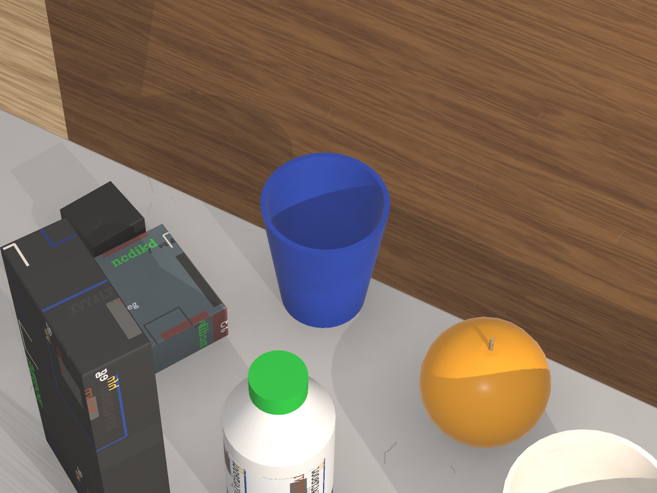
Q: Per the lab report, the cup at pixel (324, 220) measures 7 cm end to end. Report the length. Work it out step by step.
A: Physical span = 7.0 cm, as given
Answer: 7.0 cm
